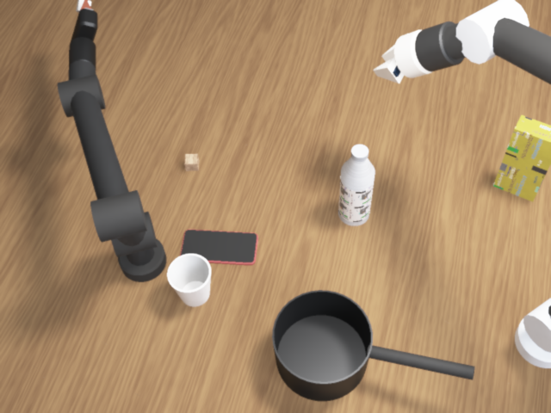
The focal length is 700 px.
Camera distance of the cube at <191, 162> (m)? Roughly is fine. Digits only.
1.5

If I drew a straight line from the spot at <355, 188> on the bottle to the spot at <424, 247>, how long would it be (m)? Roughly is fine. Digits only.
0.2

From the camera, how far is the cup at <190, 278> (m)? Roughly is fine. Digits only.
1.4

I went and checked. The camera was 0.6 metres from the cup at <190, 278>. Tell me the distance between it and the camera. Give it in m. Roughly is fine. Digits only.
0.6

